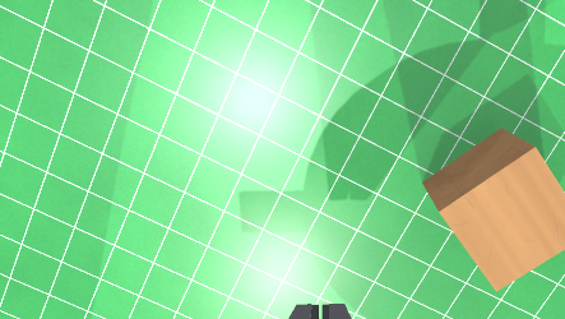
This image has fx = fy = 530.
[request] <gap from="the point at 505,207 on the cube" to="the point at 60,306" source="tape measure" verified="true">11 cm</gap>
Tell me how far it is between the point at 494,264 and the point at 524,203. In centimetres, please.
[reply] 1.4cm
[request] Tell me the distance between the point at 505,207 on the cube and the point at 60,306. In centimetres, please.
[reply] 11cm
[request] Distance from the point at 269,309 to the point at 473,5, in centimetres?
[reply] 8.5cm
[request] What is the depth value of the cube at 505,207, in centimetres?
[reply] 9.7cm
